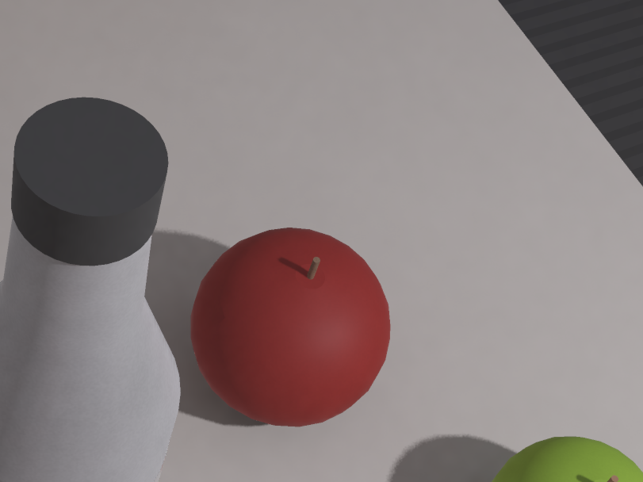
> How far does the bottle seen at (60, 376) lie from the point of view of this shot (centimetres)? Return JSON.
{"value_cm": 30.4}
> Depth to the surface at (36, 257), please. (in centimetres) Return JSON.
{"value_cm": 27.7}
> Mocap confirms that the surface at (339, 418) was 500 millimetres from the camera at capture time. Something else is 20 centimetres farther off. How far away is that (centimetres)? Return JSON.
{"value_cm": 70}
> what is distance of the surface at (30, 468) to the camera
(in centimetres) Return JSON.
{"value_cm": 31.1}
